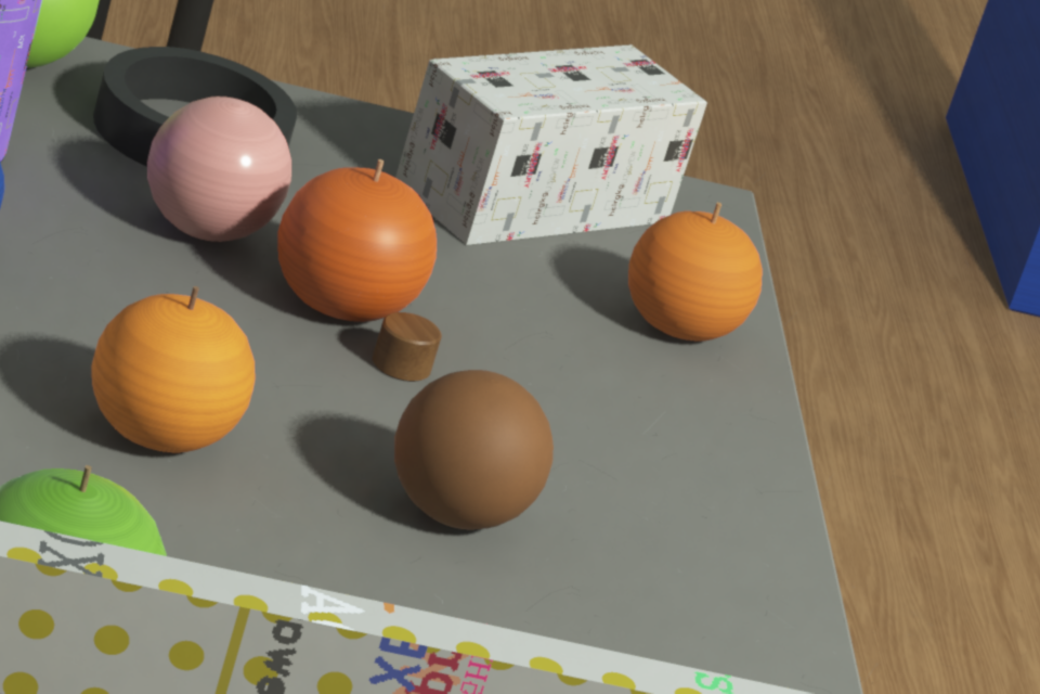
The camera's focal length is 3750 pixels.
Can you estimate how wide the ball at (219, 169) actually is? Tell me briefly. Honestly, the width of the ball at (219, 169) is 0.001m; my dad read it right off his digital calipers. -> That 0.001m doesn't fit this picture. I'd estimate 0.07m.
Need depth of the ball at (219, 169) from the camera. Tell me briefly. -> Approximately 1.7m.
